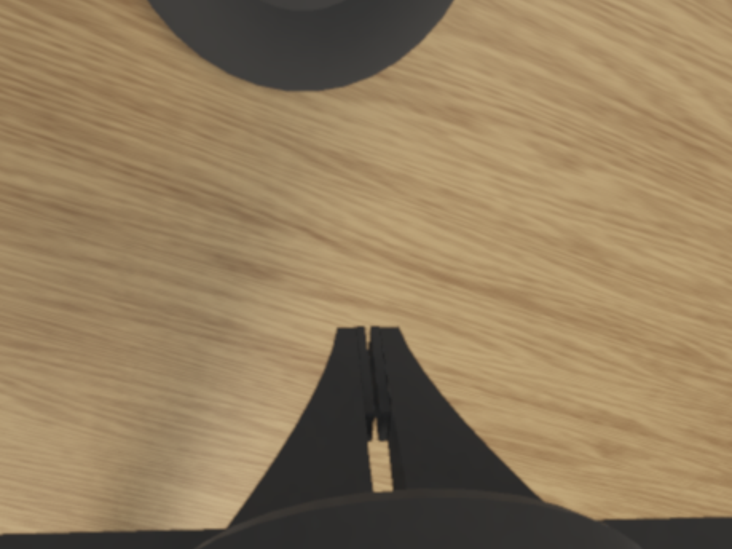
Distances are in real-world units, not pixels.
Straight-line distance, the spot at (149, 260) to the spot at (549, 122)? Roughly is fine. 24 centimetres
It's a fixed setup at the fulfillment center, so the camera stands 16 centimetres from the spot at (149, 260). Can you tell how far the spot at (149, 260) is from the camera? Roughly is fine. 16 centimetres
